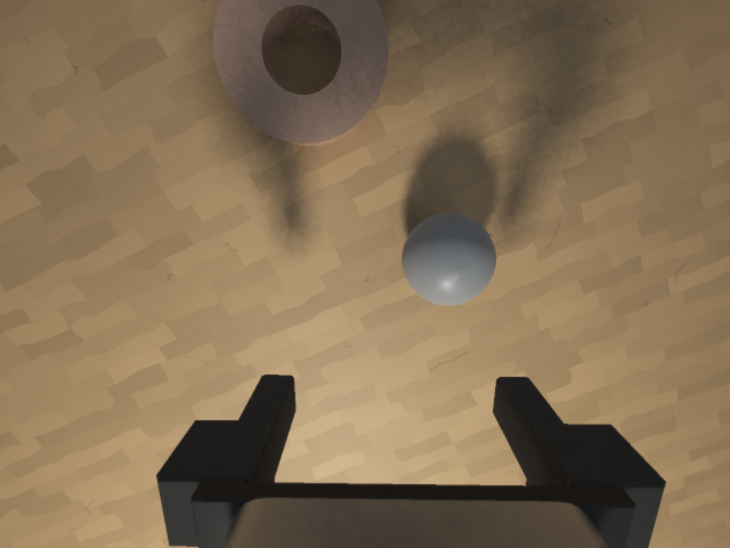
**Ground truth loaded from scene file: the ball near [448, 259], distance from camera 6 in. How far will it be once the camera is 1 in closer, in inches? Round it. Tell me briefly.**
It works out to 5 in.

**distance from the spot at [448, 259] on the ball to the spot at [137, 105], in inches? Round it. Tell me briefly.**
I get 6 in.

